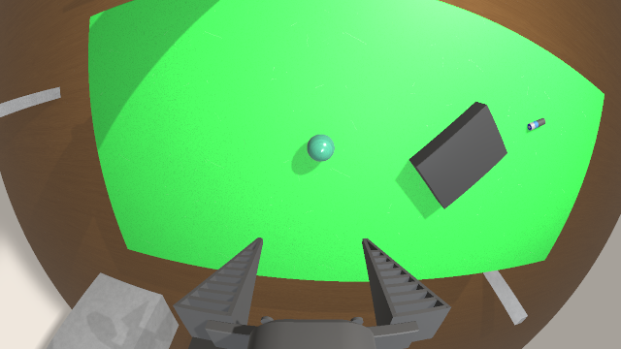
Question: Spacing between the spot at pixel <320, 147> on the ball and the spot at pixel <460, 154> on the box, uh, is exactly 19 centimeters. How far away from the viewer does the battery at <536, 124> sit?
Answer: approx. 27.3 centimeters

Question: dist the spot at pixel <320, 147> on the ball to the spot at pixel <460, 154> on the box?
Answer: 19 centimeters

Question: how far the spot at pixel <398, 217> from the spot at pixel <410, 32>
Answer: approx. 26.8 centimeters

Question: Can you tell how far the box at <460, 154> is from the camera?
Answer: approx. 28.3 centimeters

